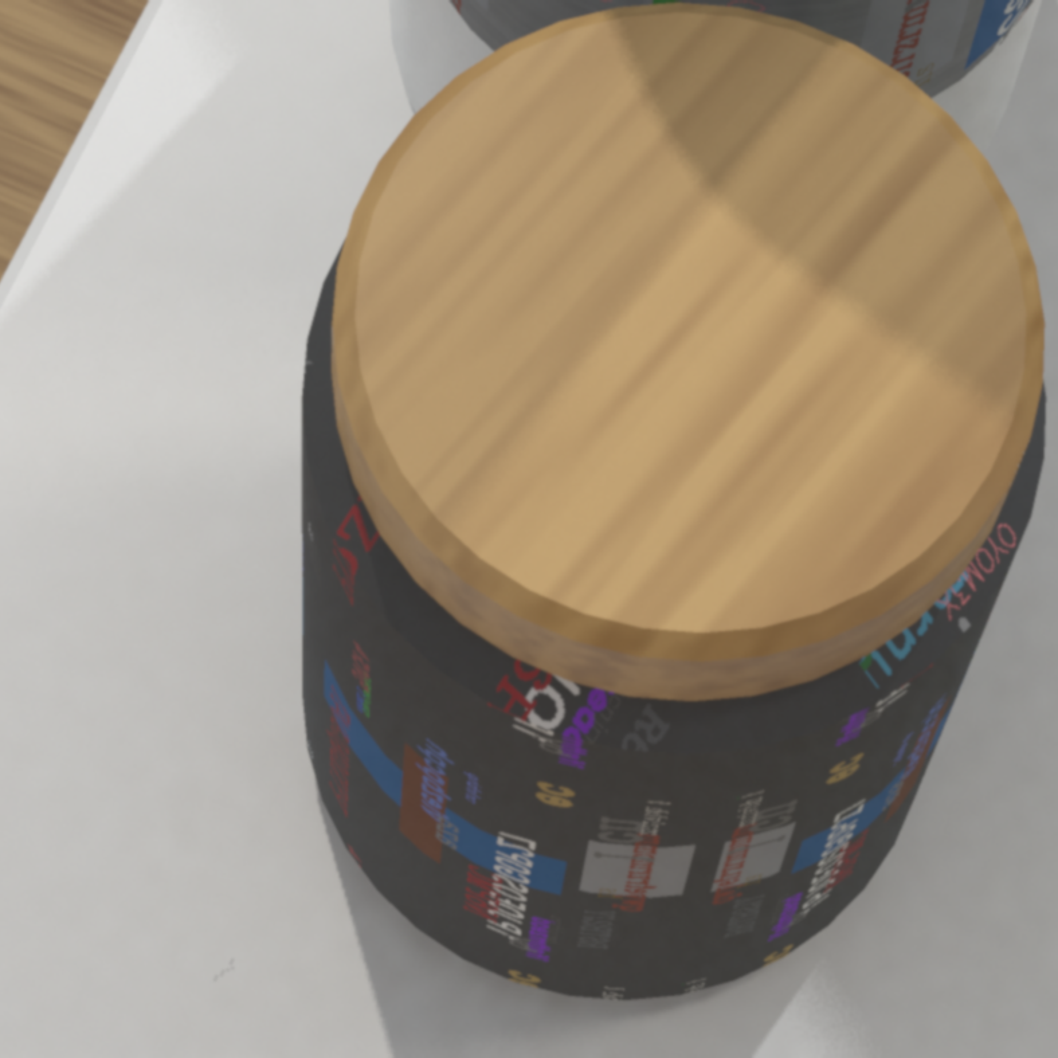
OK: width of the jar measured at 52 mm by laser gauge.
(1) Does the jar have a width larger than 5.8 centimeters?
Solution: no
